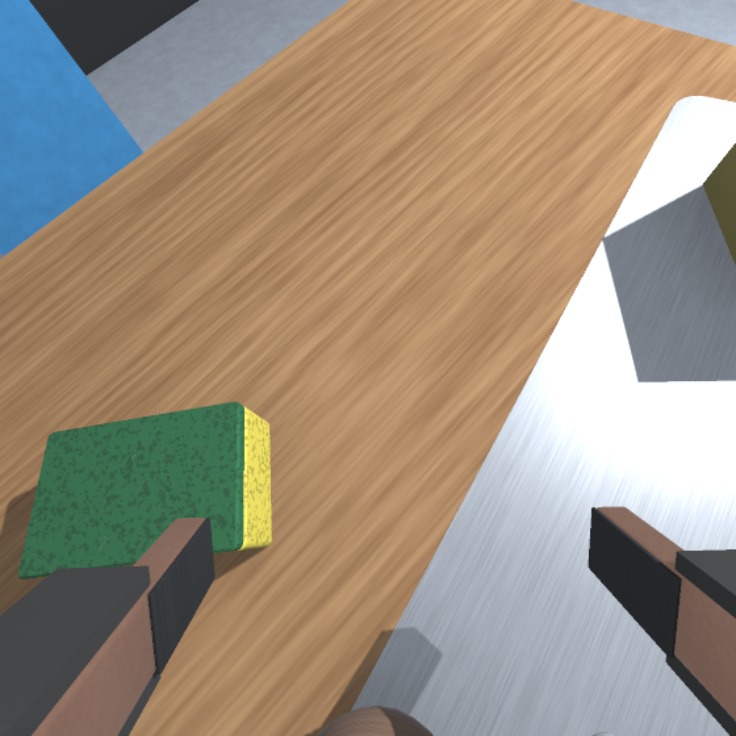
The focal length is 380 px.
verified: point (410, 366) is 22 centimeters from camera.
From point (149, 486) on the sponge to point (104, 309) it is 16 centimeters.
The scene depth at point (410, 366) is 22 centimeters.
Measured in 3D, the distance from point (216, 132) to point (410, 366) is 28 centimeters.
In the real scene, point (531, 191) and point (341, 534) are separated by 25 centimeters, point to point.
